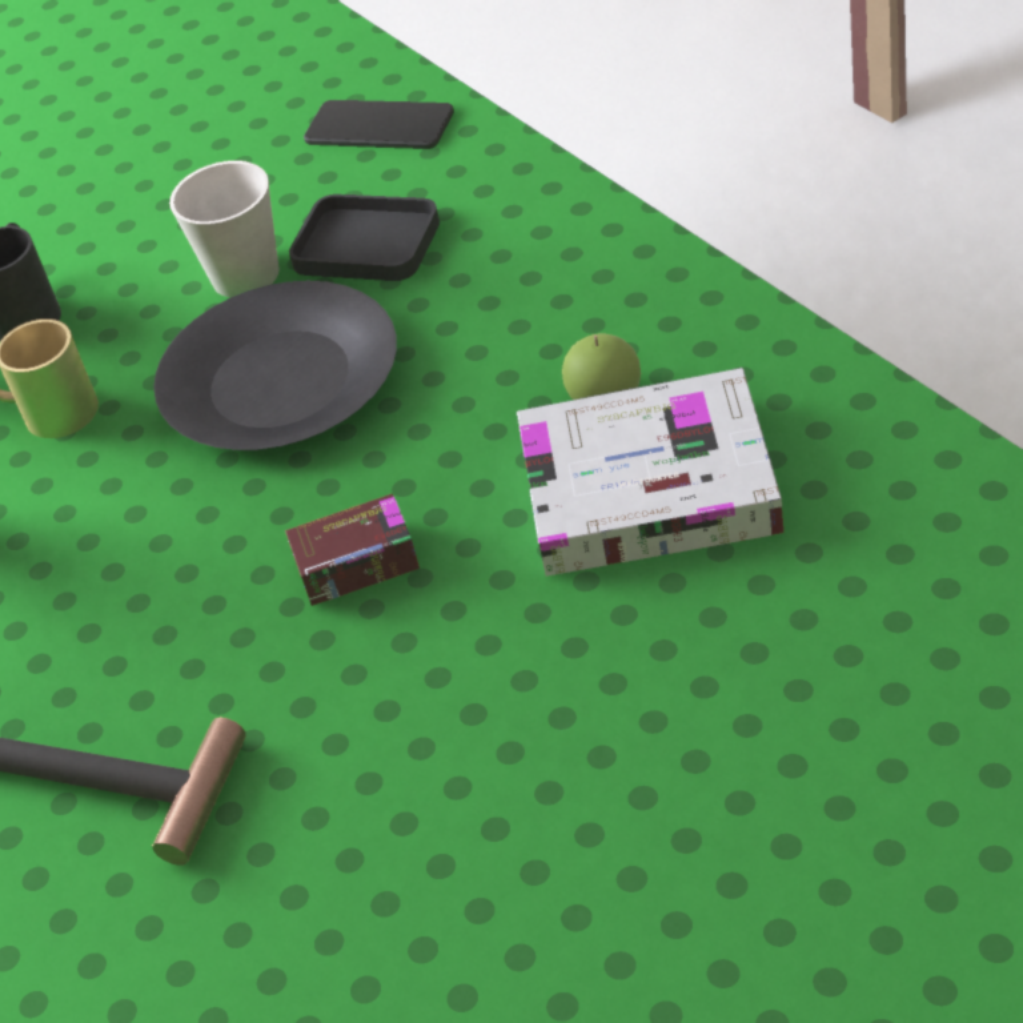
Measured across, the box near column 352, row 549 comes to 0.06 m.
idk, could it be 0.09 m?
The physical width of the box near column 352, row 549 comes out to 0.06 m.
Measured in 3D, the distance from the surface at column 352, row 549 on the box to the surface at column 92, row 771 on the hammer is 0.26 m.
